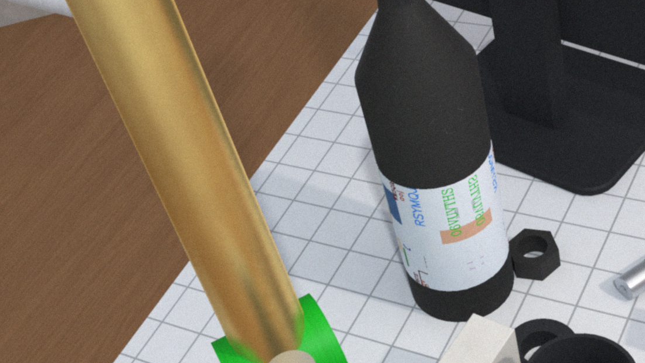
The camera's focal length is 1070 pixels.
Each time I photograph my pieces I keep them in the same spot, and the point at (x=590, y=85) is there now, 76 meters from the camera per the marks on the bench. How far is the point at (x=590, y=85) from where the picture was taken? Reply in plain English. It looks closer to 1.04 meters, so I'd double-check that 76 meters.
